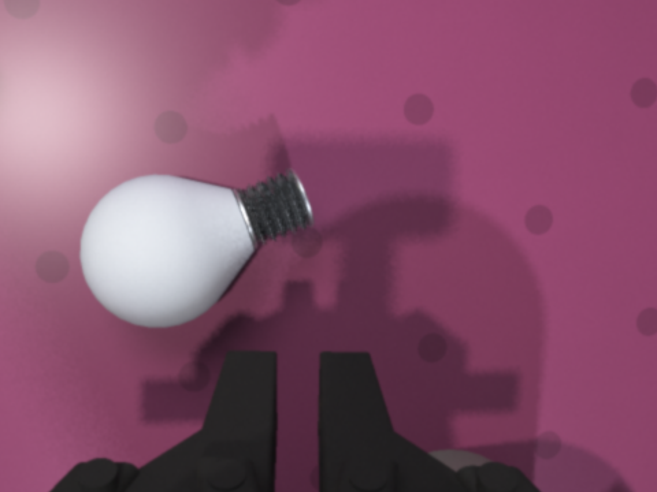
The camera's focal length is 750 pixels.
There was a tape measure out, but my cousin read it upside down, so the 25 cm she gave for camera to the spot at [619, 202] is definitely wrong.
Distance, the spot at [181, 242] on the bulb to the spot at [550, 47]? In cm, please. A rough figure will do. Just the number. 13
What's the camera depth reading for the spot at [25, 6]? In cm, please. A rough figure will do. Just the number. 19
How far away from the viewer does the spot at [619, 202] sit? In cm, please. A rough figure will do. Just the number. 23
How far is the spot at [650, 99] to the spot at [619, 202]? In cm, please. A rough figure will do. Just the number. 3
